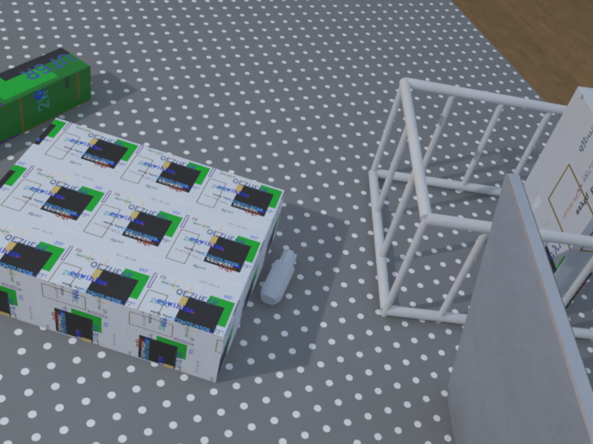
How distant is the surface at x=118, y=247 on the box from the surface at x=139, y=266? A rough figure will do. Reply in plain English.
About 2 cm apart.
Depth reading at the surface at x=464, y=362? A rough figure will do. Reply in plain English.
49 cm, roughly.
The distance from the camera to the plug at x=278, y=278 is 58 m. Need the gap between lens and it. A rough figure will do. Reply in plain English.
About 58 cm, going by the photo. Is 58 m a typo?
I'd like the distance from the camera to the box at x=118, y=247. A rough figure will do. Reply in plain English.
52 cm, roughly.
